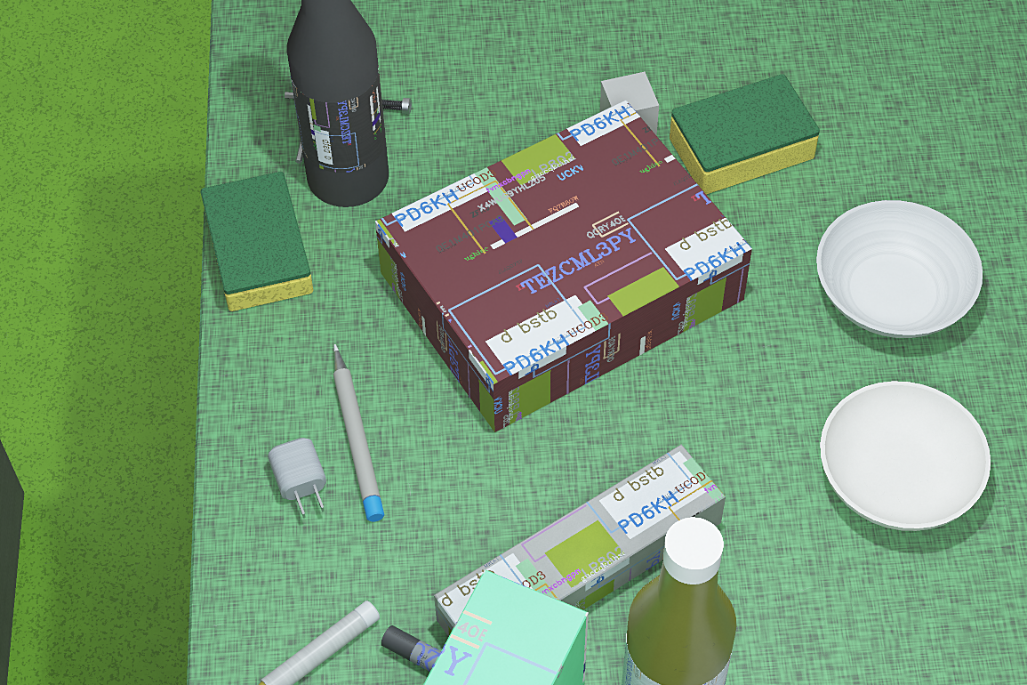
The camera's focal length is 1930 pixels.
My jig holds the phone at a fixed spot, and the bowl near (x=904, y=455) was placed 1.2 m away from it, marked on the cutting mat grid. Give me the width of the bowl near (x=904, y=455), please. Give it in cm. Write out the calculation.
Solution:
Distance from the camera = 120.0 cm (as stated)
Edges: (821, 456), (989, 456)
Size in the image = 989 − 821 = 168 px
Real size = distance from the camera × size in the image ÷ focal length = 120.0 × 168 ÷ 1930 = 10.4 cm
